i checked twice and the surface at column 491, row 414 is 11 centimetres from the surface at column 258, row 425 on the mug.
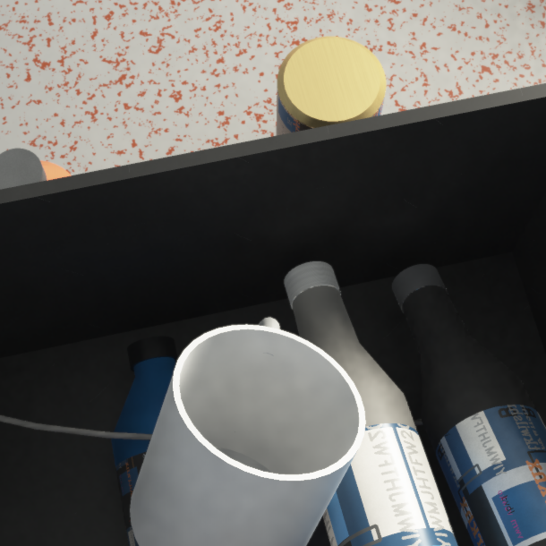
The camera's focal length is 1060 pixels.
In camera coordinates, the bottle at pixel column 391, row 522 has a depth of 45 centimetres.
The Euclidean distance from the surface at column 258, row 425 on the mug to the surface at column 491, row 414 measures 11 centimetres.
